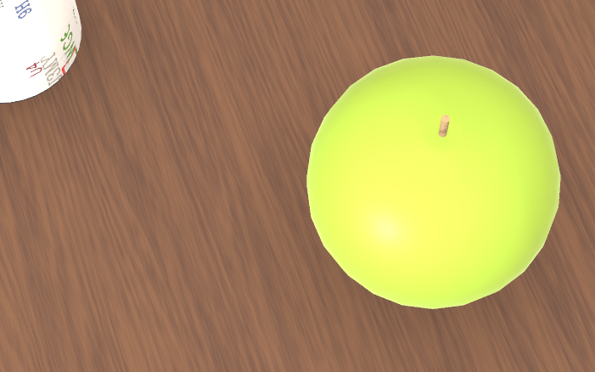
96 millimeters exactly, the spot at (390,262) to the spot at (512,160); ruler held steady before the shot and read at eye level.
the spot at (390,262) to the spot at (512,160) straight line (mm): 96
